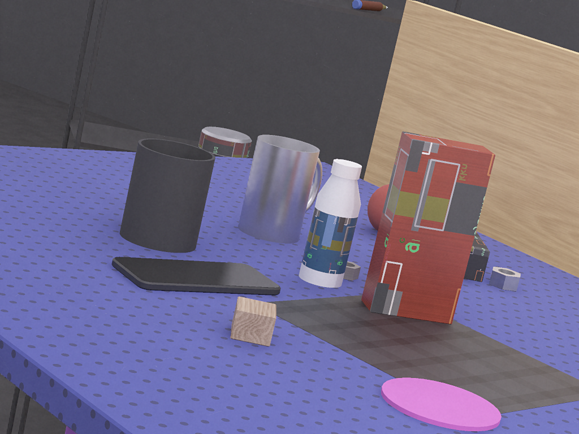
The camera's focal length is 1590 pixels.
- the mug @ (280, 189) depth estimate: 1.76 m.
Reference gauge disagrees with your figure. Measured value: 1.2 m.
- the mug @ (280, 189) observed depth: 1.2 m.
